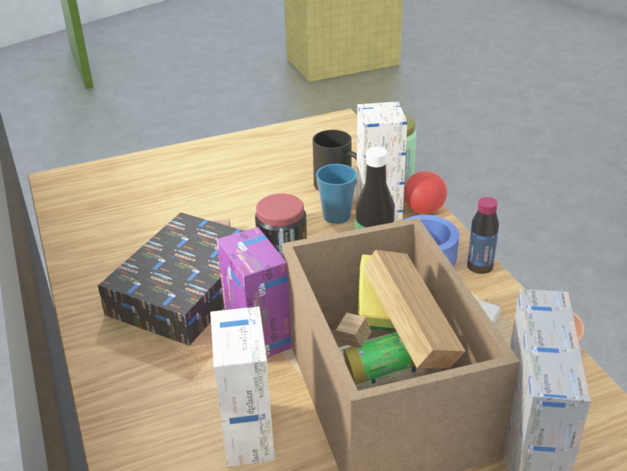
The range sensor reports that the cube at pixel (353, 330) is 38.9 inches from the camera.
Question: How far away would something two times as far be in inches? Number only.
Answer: 77.8

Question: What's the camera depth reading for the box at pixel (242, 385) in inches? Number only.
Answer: 36.5

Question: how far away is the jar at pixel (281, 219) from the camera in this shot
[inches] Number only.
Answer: 50.5

